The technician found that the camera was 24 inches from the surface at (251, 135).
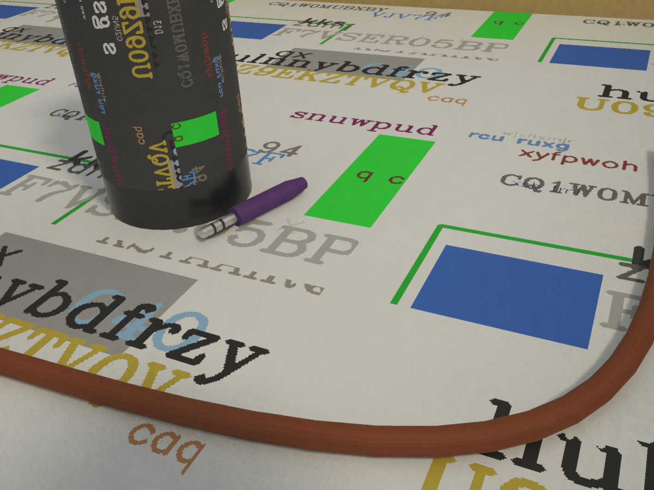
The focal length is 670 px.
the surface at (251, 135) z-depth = 24 inches
